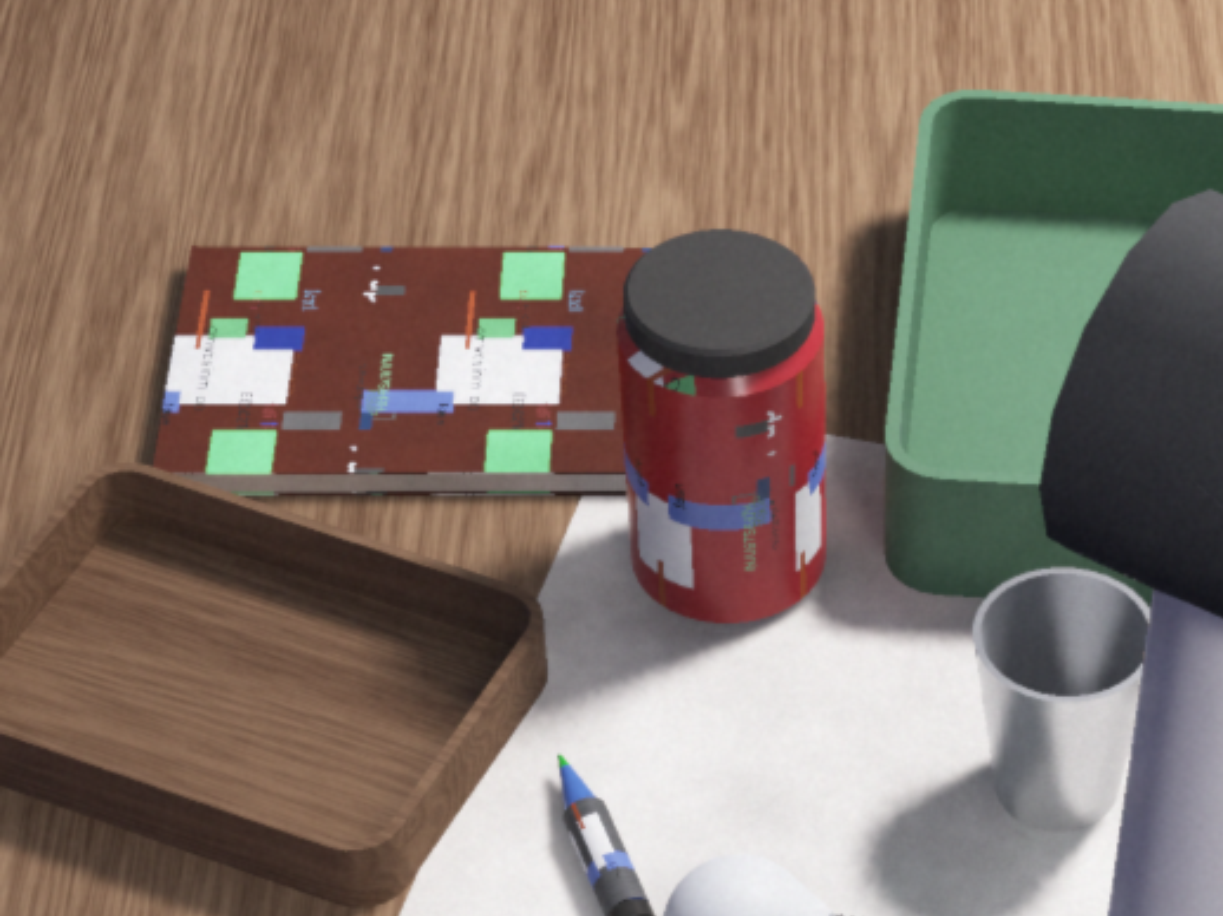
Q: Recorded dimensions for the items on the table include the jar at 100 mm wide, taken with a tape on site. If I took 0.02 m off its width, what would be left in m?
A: 0.08 m
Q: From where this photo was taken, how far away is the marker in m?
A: ~1.85 m
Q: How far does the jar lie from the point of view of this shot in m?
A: ~1.88 m
